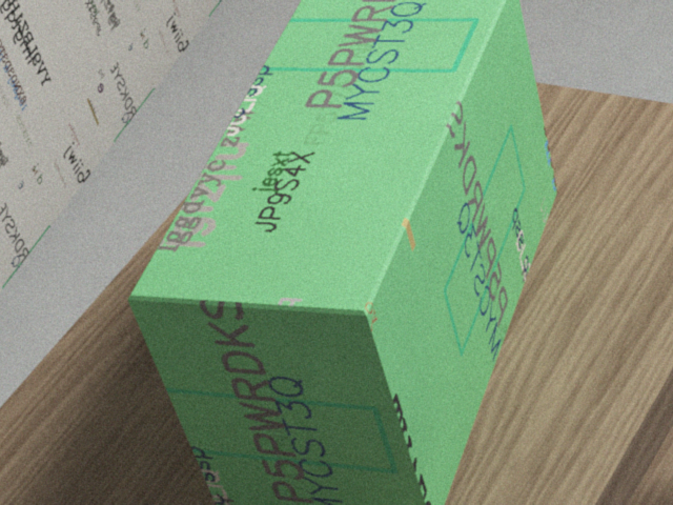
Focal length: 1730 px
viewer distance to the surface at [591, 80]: 152cm
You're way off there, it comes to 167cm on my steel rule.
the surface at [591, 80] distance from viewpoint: 167cm
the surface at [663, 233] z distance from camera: 53.2cm
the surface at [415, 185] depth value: 44.3cm
